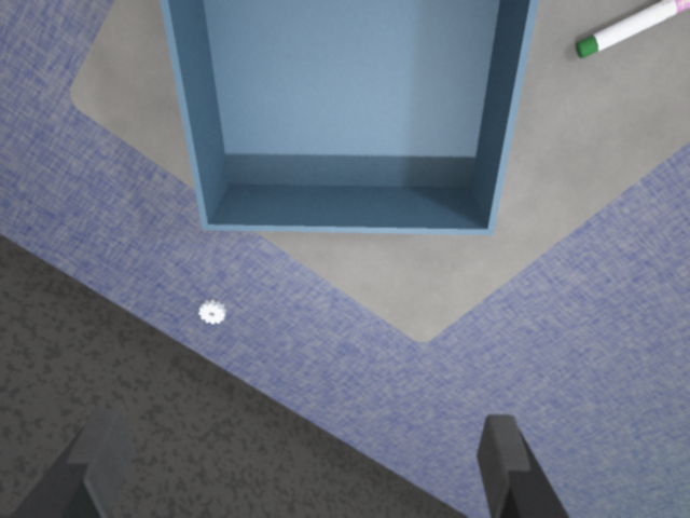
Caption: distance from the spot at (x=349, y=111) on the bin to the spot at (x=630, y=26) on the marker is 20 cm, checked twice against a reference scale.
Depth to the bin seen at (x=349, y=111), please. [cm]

Around 38.2 cm

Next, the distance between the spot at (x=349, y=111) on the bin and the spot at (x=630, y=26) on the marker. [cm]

20 cm

